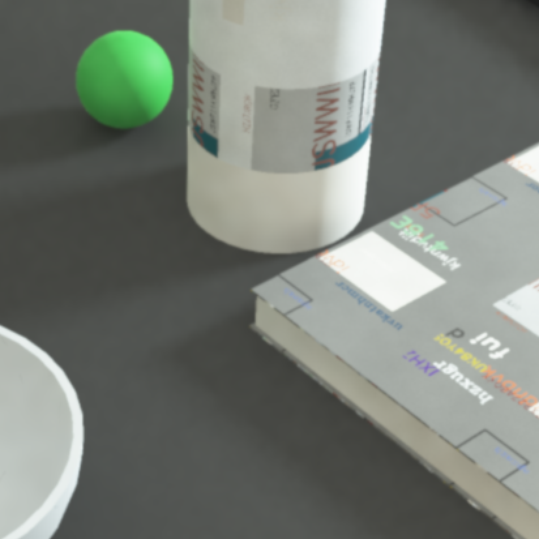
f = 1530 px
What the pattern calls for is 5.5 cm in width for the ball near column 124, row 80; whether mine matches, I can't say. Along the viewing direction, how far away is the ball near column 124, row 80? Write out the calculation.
Physical size ≈ 4.3 cm
Edges: (76, 79), (171, 79)
Size in pixels = 171 - 76 = 95 px
Depth = focal length · physical size / size in pixels = 1530 · 4.3 / 95 = 69.3 cm
